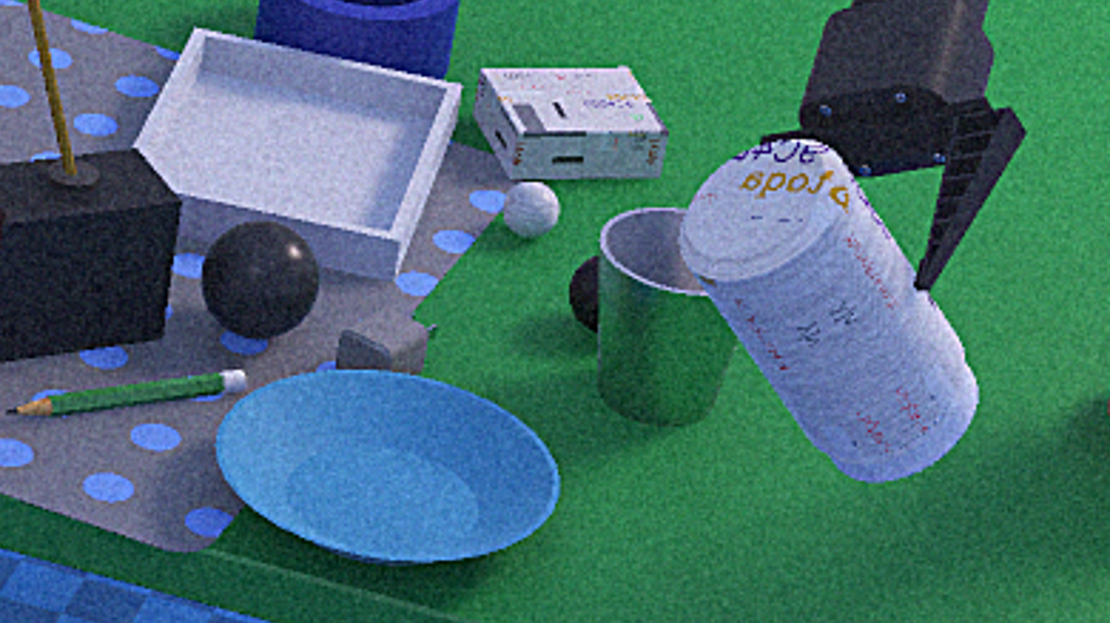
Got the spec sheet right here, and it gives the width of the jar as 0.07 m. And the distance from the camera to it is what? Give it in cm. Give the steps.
Real size ≈ 7.0 cm (your figure)
Edge pixels: (755, 362), (907, 261)
Apparent size = √((907 − 755)² + (362 − 261)²) = 182 px
Focal length ≈ 4630 px
Depth = focal length × real size / apparent size = 4630 × 7.0 / 182 = 178.1 cm
